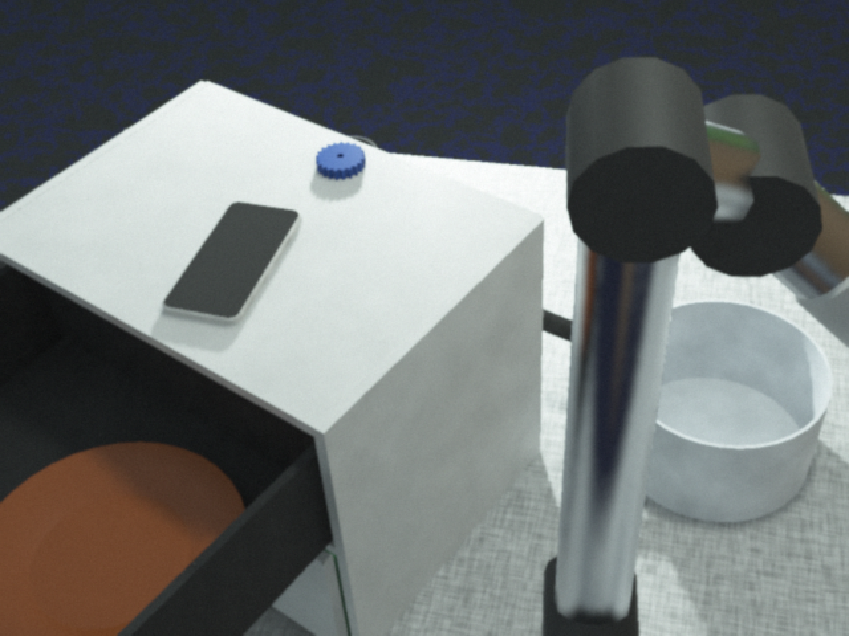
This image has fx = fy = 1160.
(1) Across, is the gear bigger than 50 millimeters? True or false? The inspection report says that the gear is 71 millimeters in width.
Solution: True
